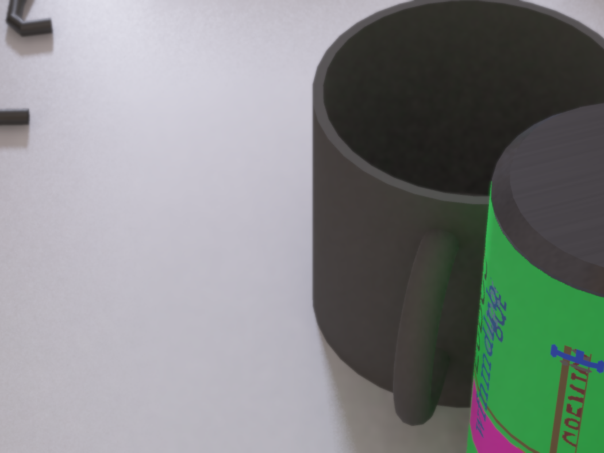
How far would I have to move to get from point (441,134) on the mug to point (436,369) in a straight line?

0.094 m

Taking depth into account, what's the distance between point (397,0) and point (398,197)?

0.205 m

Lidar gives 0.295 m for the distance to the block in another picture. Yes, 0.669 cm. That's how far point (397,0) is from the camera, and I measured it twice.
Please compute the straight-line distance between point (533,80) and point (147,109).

0.144 m

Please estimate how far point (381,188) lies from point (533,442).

0.082 m

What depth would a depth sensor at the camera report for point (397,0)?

0.669 cm can't be right. It looks like about 0.669 m.

